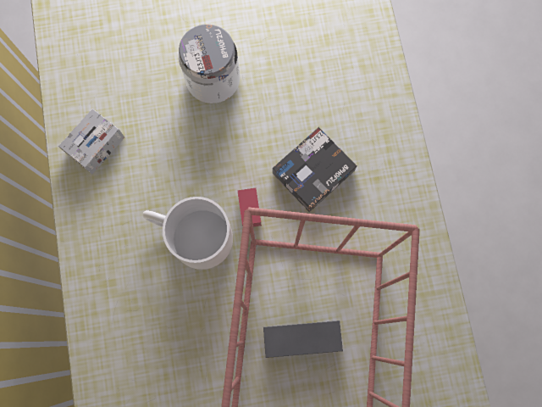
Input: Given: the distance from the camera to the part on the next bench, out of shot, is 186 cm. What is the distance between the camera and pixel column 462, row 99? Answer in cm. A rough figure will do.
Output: 157 cm
